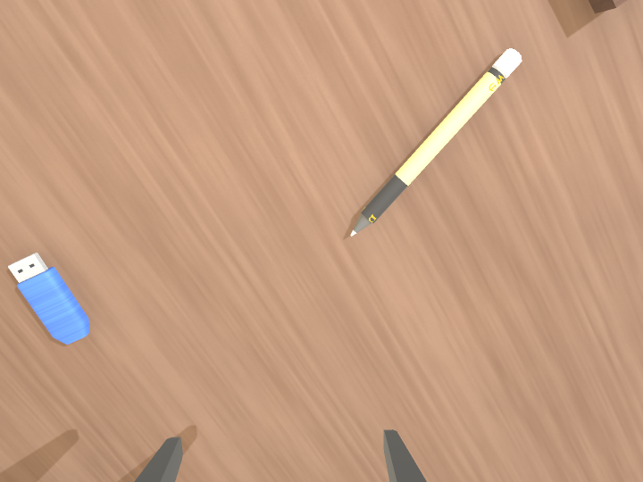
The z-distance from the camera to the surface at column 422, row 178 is 8.4 in.
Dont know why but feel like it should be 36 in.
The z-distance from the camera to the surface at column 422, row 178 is 8.4 in.
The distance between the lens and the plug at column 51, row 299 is 8.6 in.
